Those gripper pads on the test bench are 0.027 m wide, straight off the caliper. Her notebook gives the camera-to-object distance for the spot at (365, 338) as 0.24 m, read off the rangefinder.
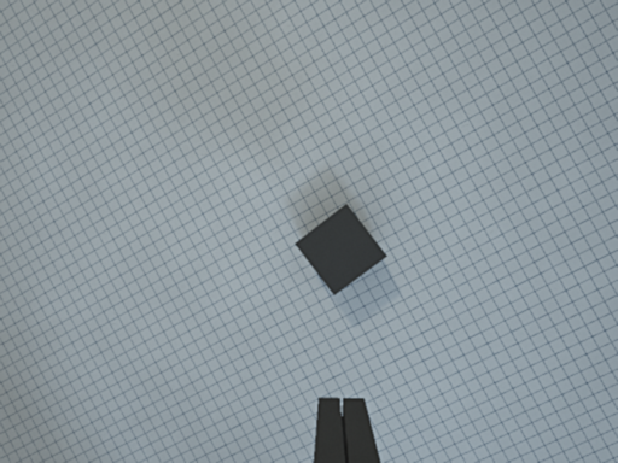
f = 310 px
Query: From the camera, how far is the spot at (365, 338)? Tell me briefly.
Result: 0.24 m from the camera.
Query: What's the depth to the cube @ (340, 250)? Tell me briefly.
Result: 0.198 m.
